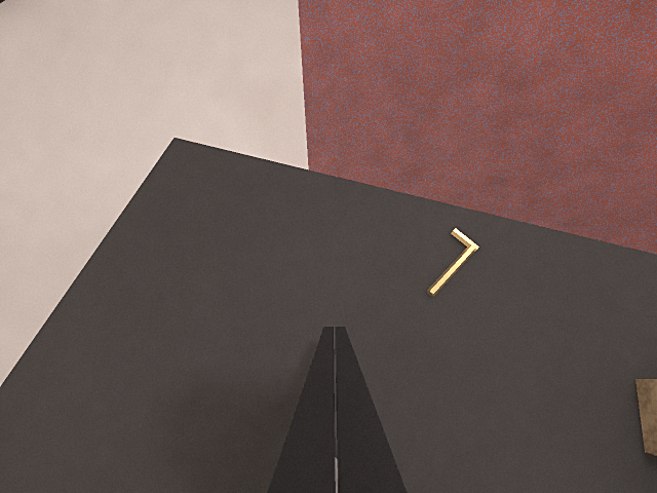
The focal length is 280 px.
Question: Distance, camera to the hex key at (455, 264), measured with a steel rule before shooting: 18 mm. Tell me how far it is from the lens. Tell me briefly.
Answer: Roughly 18.3 centimeters. The 18 mm figure must have the wrong number or unit.

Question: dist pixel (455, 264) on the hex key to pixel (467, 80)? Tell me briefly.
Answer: roughly 40.6 centimeters

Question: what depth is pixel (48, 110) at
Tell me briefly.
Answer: Roughly 124.1 centimeters.

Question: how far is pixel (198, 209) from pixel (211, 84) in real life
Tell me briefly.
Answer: Approximately 142.2 centimeters.

